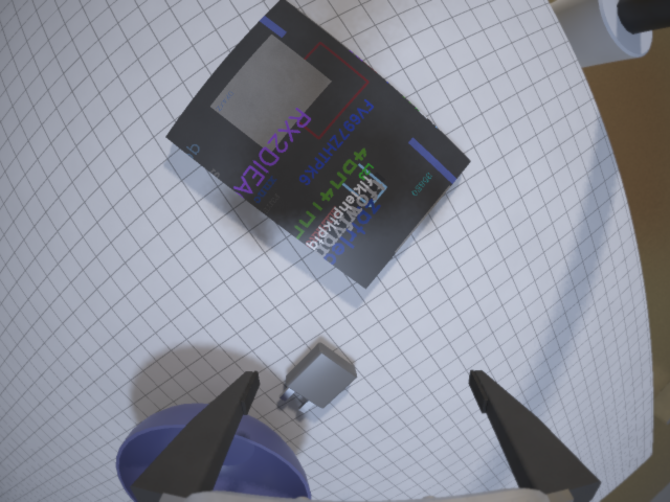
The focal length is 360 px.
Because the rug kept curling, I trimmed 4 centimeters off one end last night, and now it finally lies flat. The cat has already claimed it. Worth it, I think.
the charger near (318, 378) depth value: 29 centimeters
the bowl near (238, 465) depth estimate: 32 centimeters
